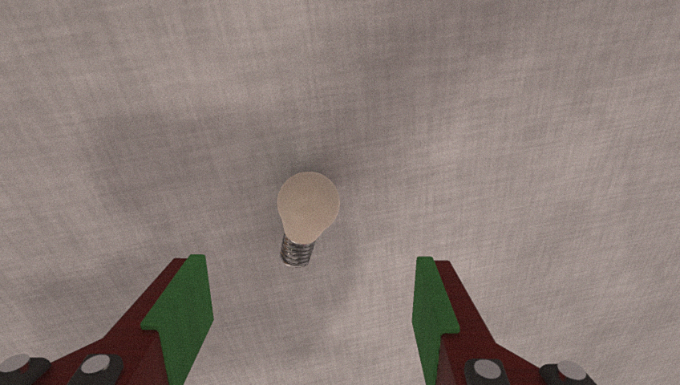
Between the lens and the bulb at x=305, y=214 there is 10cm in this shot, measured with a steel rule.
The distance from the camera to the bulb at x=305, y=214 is 10cm.
